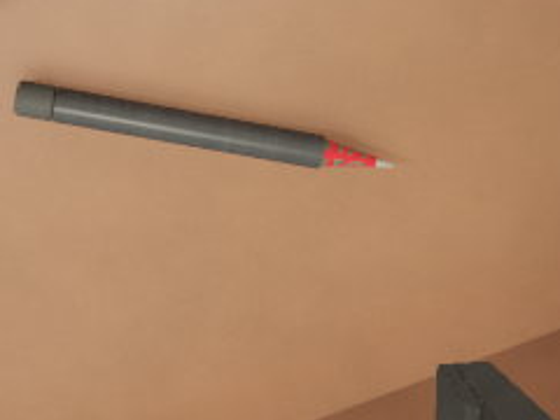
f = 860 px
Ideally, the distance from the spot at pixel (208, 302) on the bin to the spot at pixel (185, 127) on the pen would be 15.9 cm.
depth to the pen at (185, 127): 25 cm
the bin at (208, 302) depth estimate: 29.8 cm
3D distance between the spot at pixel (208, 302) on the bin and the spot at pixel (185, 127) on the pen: 7.4 cm
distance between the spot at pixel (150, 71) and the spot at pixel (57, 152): 4 cm
